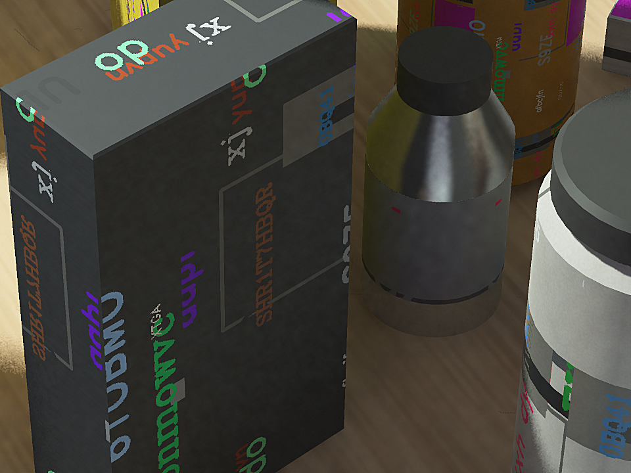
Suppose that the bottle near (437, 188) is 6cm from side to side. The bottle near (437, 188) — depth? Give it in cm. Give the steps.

Actual span ≈ 6.0 cm, as given
Endpoints: (364, 178), (511, 185)
Span in pixels = √((511 − 364)² + (185 − 178)²) = 147 px
Focal length ≈ 2400 px
Distance = focal length × actual span ÷ span in pixels = 2400 × 6.0 ÷ 147 = 98.0 cm
